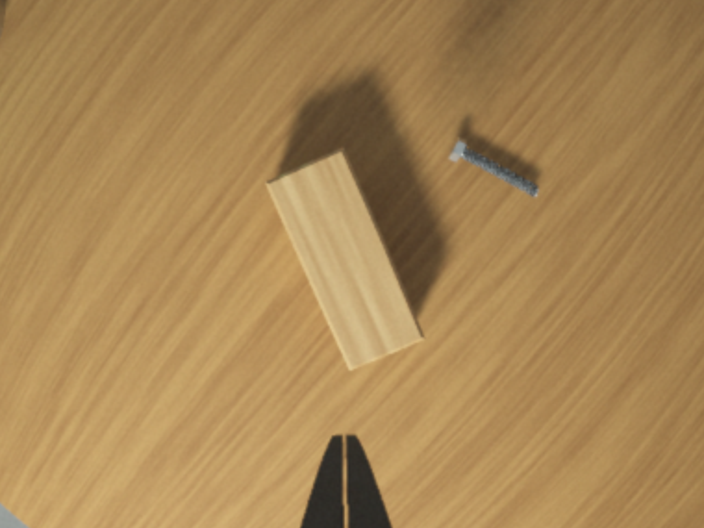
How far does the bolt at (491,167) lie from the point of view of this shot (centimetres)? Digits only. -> 22.4
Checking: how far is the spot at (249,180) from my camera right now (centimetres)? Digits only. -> 22.9
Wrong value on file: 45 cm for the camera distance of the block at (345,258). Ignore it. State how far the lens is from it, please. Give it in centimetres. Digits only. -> 20.6
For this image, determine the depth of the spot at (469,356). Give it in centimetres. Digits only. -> 24.2
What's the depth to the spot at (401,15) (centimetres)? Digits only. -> 22.1
